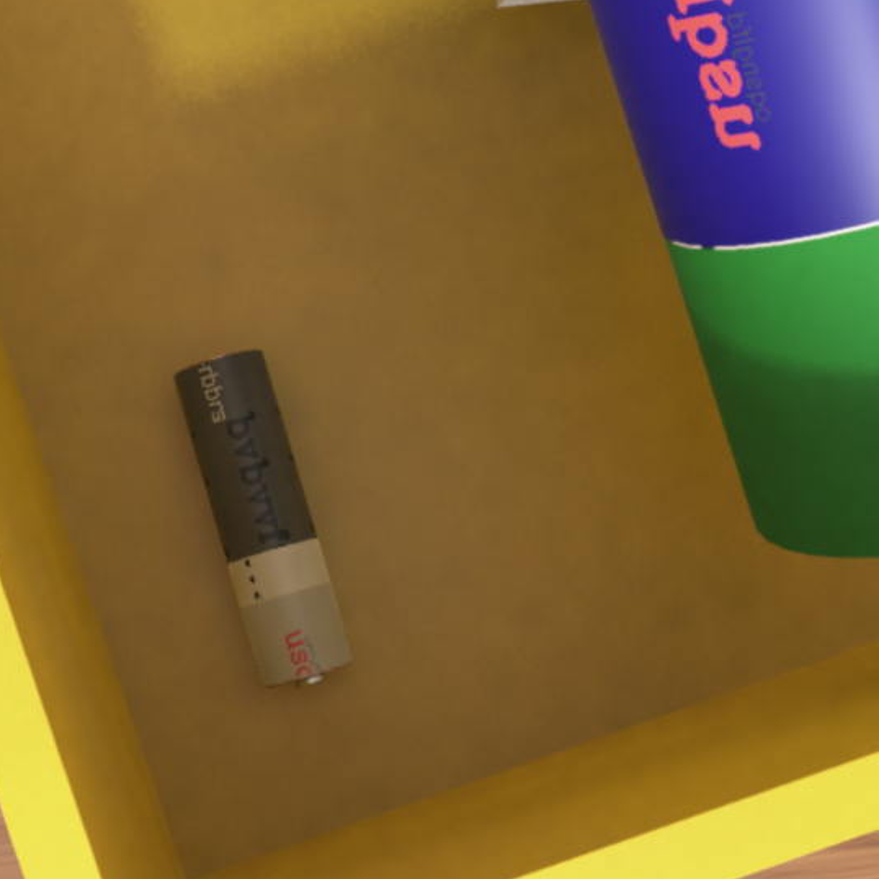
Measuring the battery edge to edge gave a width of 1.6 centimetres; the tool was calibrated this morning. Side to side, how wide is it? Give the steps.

True span ≈ 1.6 cm, as given
There's nothing to calculate: the width is 1.6 cm.
